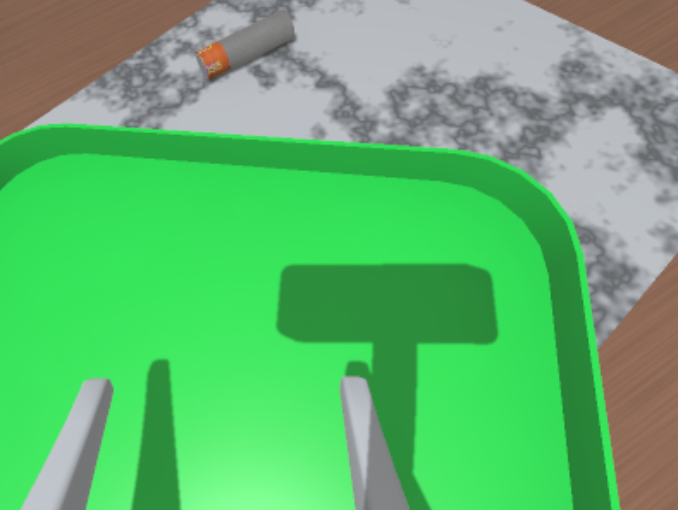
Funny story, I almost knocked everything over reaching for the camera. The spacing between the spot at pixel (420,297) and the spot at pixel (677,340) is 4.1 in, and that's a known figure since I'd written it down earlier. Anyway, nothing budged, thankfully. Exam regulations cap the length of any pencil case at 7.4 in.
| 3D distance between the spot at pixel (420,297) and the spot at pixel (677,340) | 4.1 in |
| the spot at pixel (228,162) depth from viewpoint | 8.8 in |
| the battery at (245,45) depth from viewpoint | 9.8 in |
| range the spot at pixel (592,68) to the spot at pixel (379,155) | 5.7 in |
